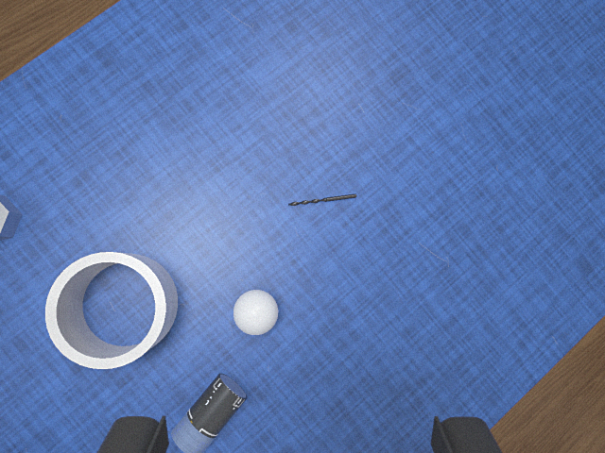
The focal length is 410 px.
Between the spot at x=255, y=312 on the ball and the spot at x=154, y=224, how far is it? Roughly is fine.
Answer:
0.13 metres
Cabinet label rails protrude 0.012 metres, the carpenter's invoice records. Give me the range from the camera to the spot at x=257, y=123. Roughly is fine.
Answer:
0.4 metres
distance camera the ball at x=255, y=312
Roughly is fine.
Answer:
0.34 metres
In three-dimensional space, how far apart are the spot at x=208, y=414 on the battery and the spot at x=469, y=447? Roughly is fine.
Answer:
0.29 metres
